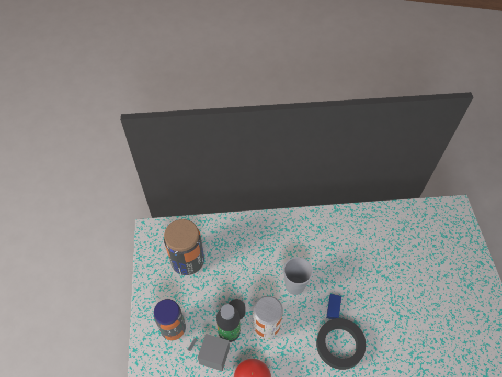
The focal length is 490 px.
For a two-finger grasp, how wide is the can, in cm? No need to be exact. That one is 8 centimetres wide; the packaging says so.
8 centimetres
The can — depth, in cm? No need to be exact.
138 centimetres
